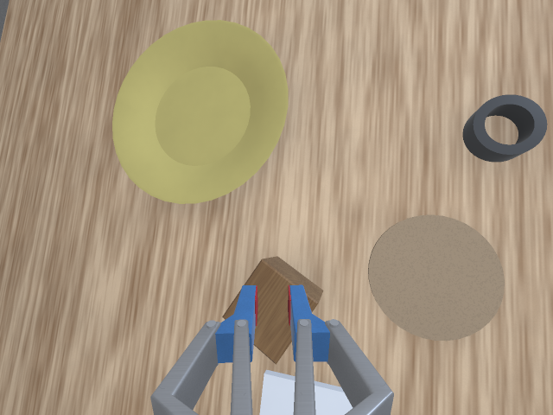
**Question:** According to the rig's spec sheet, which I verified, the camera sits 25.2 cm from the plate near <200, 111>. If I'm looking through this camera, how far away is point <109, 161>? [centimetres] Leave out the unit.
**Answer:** 27.3

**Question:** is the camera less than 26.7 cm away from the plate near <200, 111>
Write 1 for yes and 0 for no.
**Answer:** 1

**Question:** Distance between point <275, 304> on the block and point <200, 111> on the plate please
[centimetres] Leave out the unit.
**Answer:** 18.4

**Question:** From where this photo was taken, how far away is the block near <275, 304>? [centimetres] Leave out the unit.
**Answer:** 16.9

